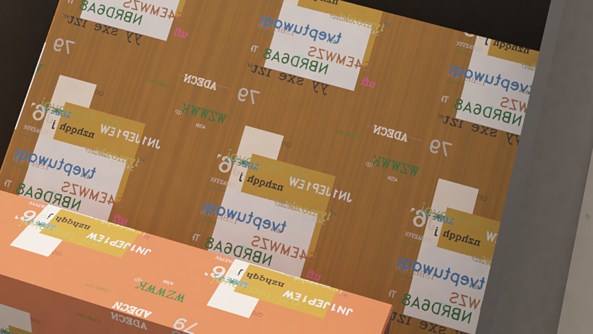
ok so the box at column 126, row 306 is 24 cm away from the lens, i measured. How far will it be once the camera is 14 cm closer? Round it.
10 cm

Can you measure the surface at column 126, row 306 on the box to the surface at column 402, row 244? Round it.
8 cm

